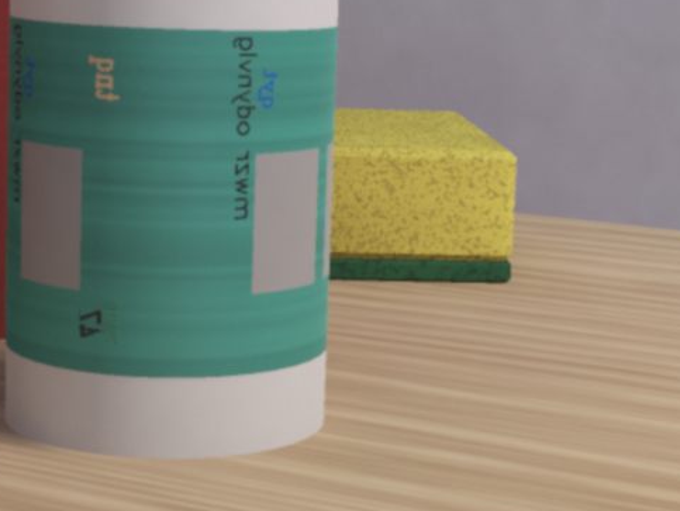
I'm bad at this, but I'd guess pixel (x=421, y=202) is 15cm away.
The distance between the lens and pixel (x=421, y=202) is 53.7cm.
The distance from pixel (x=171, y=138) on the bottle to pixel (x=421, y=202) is 19.5cm.
